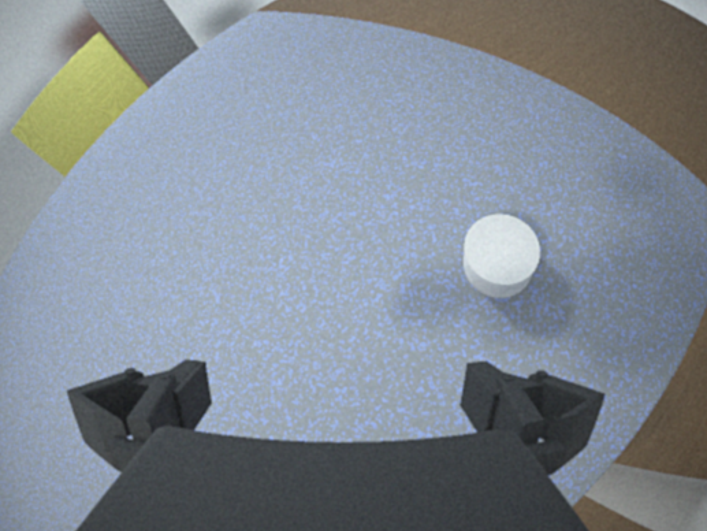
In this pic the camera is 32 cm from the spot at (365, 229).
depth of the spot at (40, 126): 148 cm
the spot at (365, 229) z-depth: 32 cm
